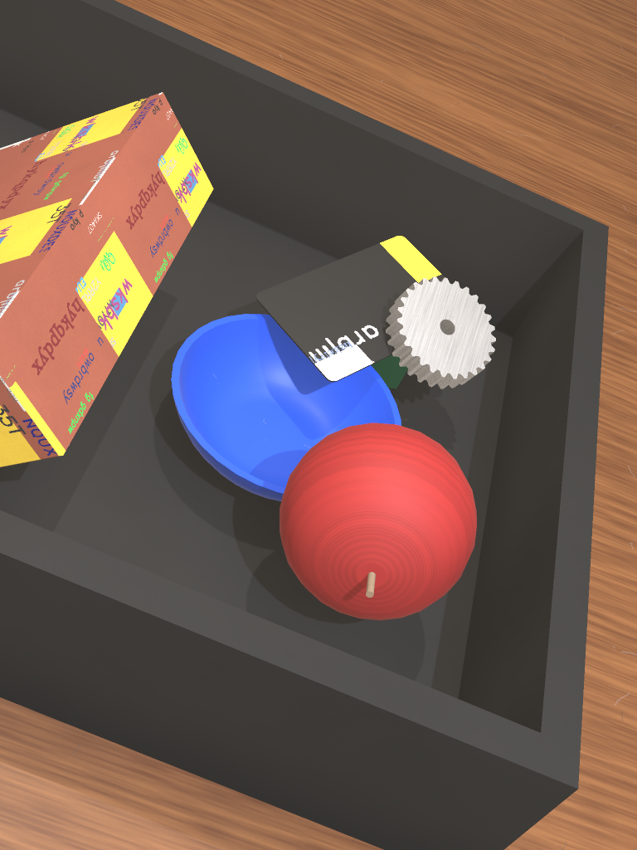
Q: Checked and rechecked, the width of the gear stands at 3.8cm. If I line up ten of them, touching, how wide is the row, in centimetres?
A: 38cm
